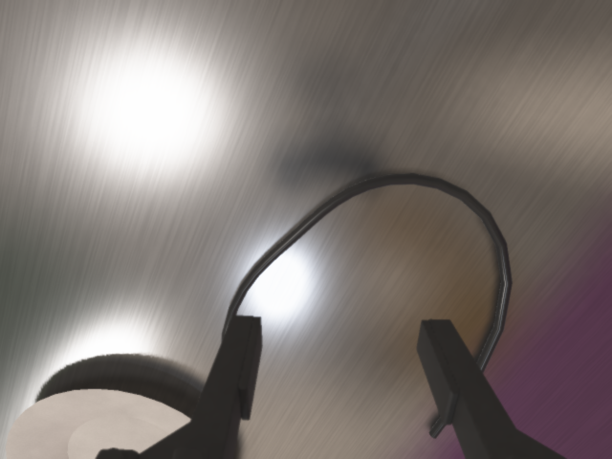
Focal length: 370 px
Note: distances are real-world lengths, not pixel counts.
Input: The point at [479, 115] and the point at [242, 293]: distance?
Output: about 15 cm
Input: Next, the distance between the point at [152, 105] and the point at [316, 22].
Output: about 8.5 cm
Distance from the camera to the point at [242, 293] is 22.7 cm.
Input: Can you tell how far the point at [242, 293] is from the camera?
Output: 22.7 cm
